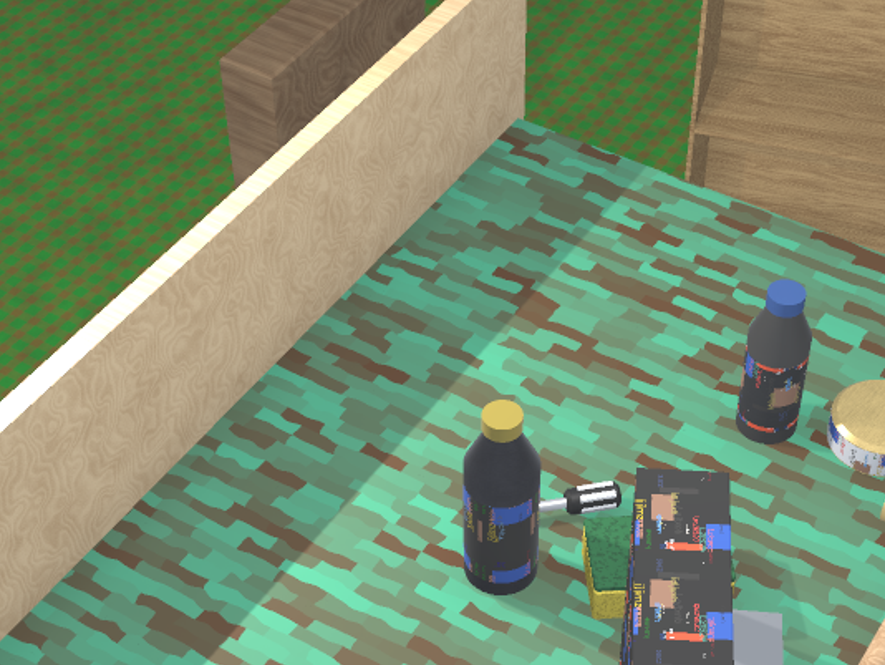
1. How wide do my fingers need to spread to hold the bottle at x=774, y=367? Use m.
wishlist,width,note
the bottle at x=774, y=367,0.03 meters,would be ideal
0.05 meters
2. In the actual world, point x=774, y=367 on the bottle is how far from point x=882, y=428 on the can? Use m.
0.11 meters
